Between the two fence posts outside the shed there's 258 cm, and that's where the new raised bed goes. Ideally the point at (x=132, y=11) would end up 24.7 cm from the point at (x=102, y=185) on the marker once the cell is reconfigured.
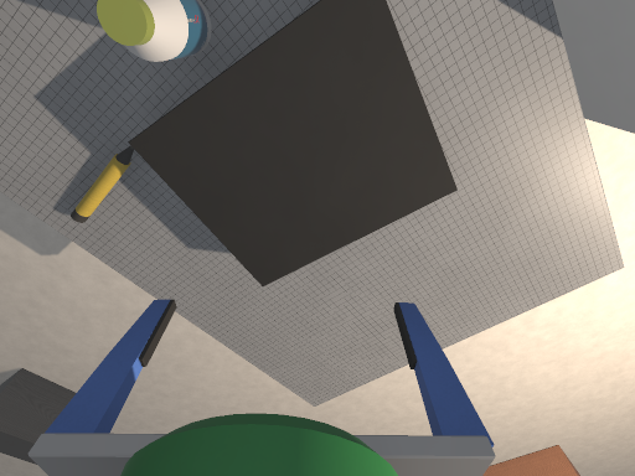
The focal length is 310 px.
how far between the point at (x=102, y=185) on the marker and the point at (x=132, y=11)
23.2 cm
